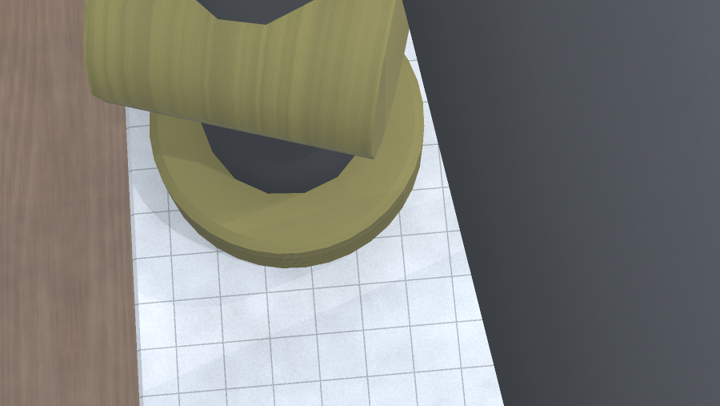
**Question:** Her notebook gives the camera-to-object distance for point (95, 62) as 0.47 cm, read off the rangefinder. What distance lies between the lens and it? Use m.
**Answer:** About 0.466 m, going by the photo. Is 0.47 cm a typo?

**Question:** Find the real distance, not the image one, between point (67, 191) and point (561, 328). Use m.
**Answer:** roughly 1.422 m

